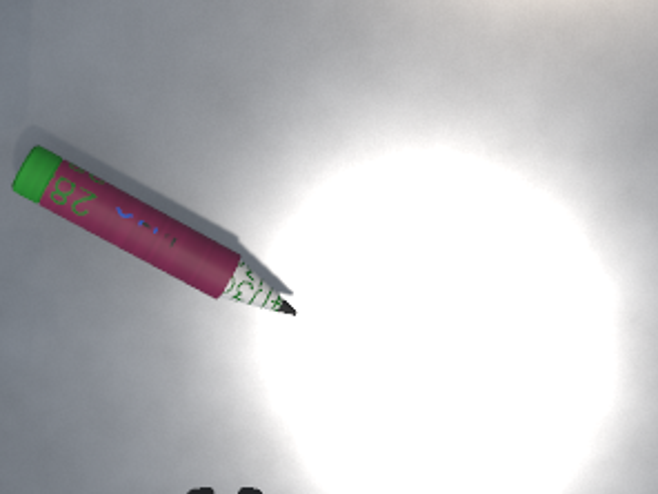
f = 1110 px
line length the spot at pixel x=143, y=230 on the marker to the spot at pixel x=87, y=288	38 millimeters
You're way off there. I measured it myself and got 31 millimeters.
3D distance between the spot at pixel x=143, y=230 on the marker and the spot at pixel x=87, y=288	31 millimeters
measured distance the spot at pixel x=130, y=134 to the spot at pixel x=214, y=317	56 millimeters
